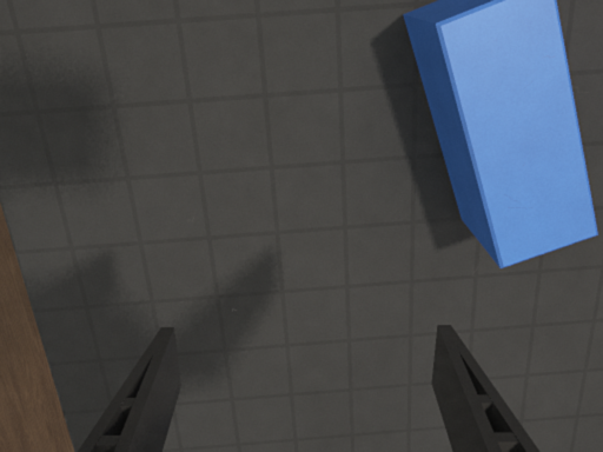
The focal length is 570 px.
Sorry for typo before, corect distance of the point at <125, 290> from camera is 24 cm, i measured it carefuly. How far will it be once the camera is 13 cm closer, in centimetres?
11 cm
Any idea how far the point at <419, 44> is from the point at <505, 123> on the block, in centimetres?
4.2 cm
